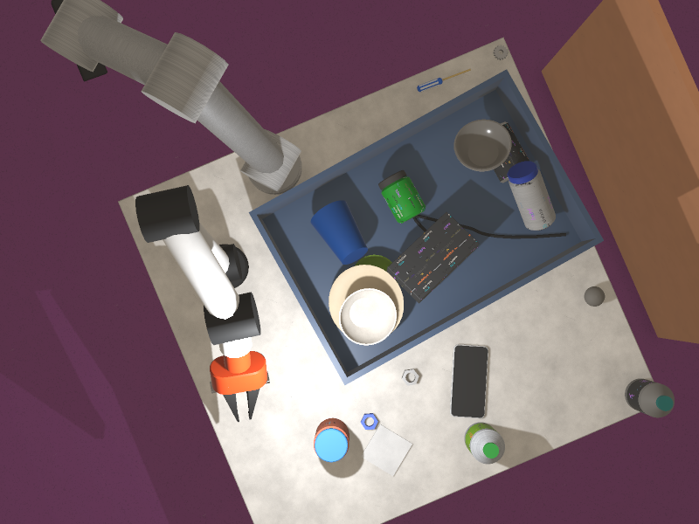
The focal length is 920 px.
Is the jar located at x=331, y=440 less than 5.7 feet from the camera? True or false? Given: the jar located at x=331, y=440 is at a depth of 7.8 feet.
false
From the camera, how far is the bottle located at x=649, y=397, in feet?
7.9 feet
